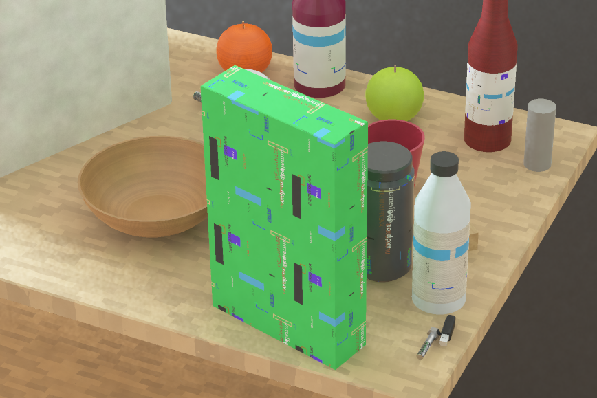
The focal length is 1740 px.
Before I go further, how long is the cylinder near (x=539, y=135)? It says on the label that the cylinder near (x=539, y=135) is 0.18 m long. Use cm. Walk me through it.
Real span ≈ 18.0 cm (your figure)
There's nothing to calculate: the length is 18.0 cm.
